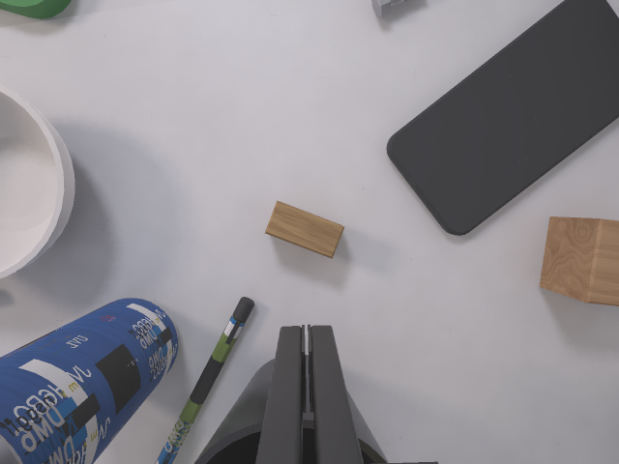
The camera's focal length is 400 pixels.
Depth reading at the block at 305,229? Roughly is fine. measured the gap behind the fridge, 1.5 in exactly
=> 8 in
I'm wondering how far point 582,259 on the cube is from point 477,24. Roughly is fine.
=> 6 in
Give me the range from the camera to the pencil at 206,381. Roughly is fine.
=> 9 in
